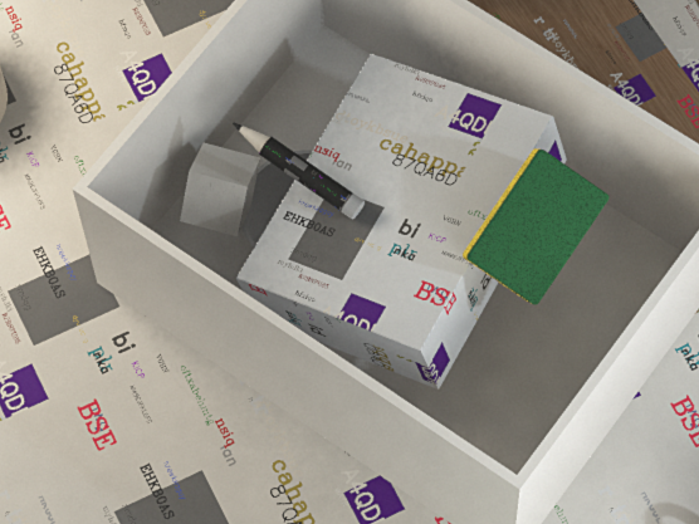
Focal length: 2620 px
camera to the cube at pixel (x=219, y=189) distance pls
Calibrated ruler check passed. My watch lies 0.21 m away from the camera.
around 2.02 m
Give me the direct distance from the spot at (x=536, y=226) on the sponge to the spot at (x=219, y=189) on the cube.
around 0.26 m
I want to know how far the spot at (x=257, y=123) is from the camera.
around 2.14 m
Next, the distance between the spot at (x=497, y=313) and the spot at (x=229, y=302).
around 0.26 m
